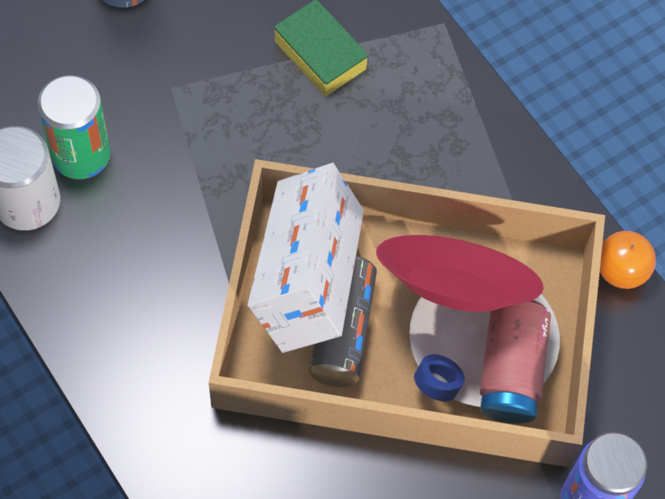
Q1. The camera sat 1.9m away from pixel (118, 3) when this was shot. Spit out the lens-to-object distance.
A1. 1.9m

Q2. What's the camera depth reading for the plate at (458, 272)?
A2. roughly 1.71m

